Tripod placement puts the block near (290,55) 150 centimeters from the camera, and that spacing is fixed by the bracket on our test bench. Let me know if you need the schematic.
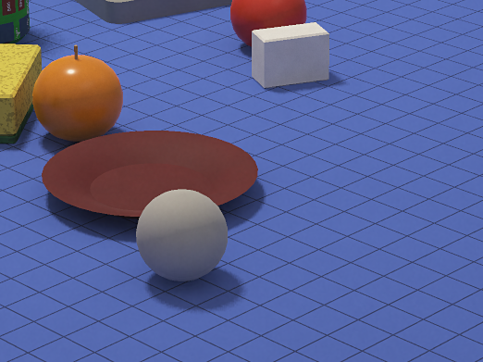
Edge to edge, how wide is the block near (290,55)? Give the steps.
Distance from the camera = 150.0 cm, as given
Endpoints: (251, 60), (329, 50)
Size in pixels = sqrt((329 - 251)^2 + (60 - 50)^2) = 79 px
Focal length ≈ 1990 px
Physical size = distance from the camera * size in pixels / focal length = 150.0 * 79 / 1990 = 6.0 cm
